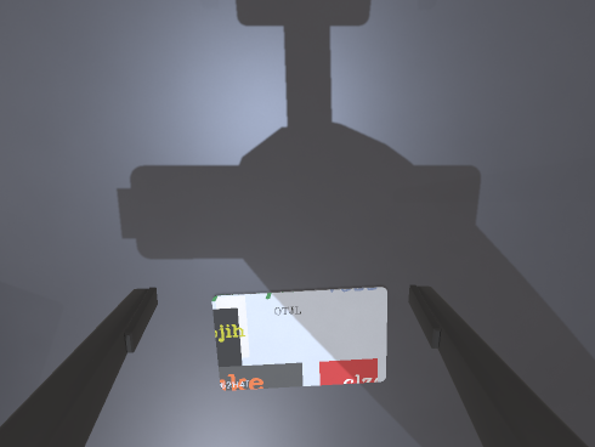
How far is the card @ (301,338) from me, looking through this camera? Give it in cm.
24 cm

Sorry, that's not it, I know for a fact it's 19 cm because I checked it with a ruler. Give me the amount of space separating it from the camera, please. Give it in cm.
19 cm

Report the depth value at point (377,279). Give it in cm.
18 cm

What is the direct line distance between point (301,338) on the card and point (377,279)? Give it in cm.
4 cm

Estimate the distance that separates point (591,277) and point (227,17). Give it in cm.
16 cm

